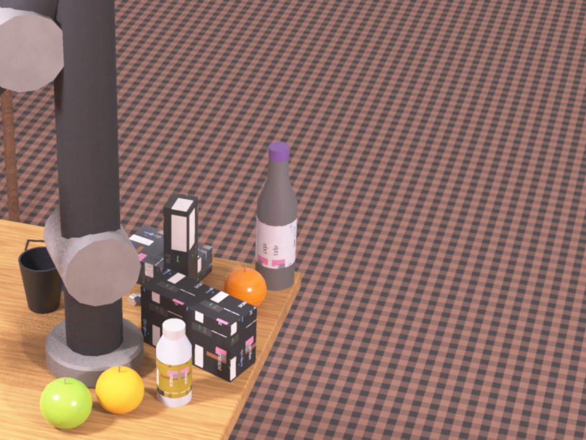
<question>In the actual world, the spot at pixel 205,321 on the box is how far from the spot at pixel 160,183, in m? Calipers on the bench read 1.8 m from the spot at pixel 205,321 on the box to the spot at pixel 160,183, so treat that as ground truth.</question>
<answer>1.8</answer>
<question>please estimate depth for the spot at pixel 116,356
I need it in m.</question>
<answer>1.79</answer>
